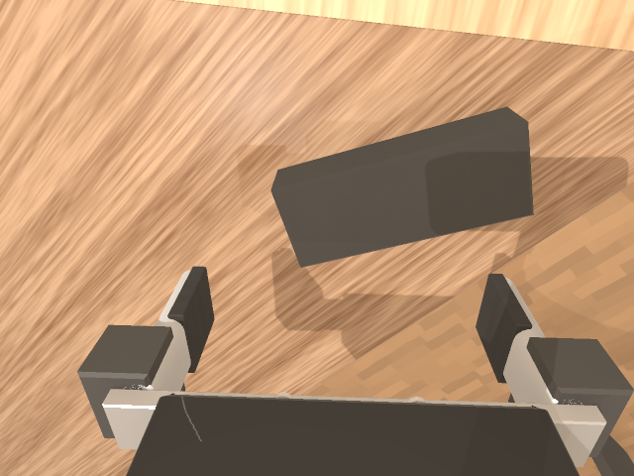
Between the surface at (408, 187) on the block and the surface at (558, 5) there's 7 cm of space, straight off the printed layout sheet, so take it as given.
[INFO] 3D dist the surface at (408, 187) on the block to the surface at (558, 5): 7 cm
